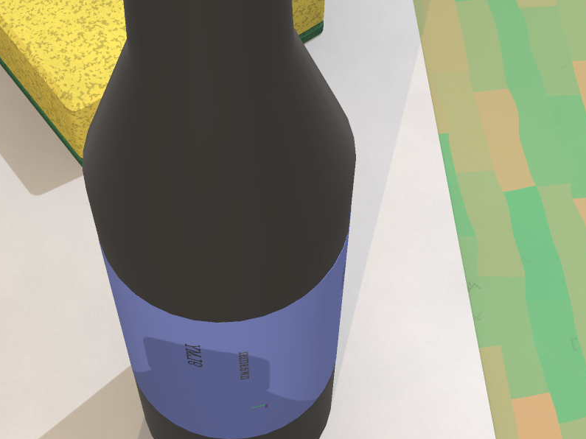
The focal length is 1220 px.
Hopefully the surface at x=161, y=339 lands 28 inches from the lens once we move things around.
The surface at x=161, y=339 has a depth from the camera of 11 inches.
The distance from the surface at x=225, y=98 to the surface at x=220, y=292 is 2 inches.
